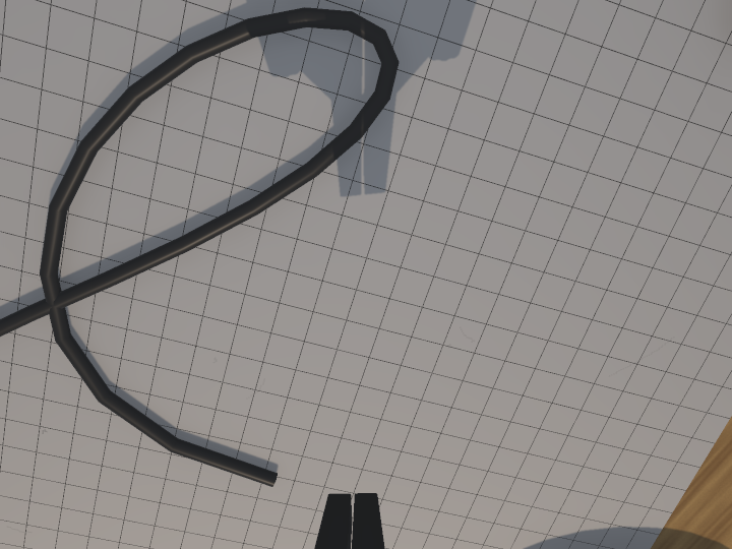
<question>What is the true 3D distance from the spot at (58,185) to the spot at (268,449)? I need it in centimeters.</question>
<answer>About 12.7cm apart.</answer>
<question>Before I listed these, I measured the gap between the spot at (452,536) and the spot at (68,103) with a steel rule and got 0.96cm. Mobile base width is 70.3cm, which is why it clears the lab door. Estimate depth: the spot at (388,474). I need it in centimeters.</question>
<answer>Close to 25.2cm.</answer>
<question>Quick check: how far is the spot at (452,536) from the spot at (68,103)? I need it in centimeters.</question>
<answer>I think there's been a mix-up: it looks like 22.9cm, not 0.96cm.</answer>
